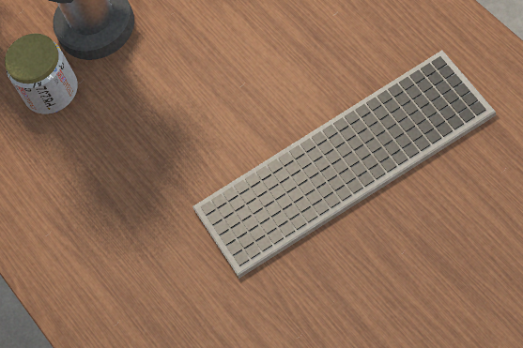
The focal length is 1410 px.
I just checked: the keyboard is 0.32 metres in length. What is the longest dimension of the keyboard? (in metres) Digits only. 0.32
